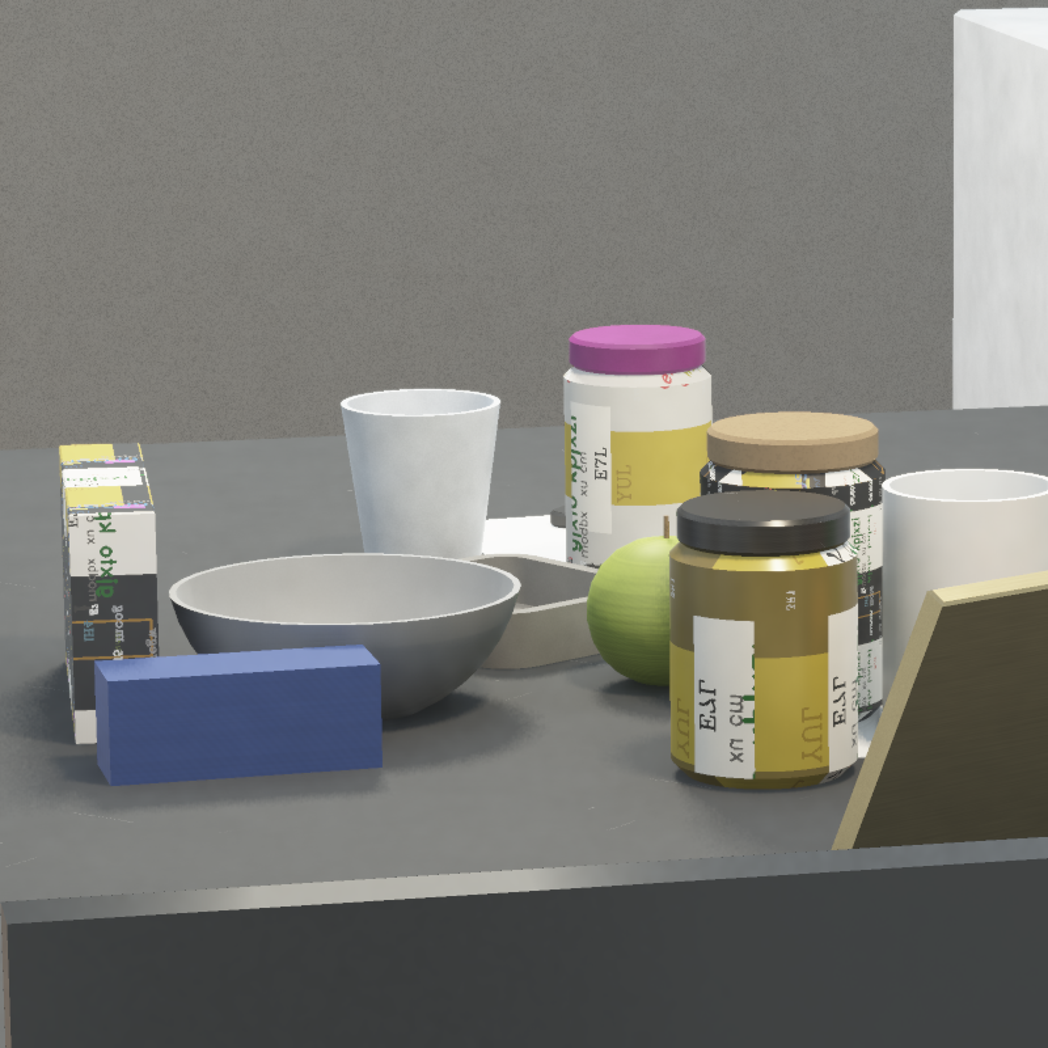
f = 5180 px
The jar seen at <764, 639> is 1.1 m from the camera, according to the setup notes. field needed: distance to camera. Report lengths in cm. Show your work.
Depth: about 110.0 cm (given)
Answer: 110.0 cm
